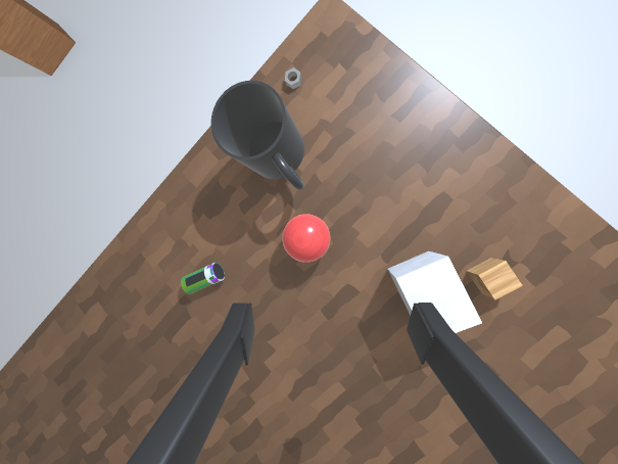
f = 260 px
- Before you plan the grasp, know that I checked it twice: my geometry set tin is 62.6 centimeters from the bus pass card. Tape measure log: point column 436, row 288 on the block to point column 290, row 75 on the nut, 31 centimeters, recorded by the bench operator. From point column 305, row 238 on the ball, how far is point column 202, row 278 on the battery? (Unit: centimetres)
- 15.5 centimeters
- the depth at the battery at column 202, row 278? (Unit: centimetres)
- 34.1 centimeters
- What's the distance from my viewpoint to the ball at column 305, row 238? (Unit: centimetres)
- 28.7 centimeters
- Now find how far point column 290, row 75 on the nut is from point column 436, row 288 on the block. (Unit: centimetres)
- 31 centimeters
